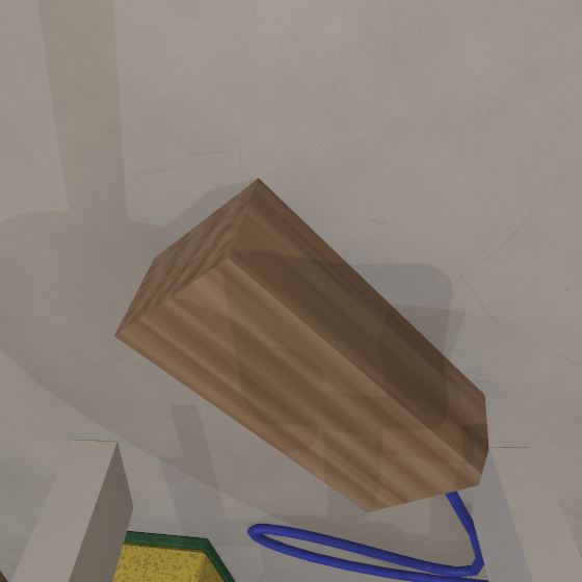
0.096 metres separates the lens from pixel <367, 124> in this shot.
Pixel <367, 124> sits 0.096 metres from the camera.
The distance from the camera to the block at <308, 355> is 0.104 metres.
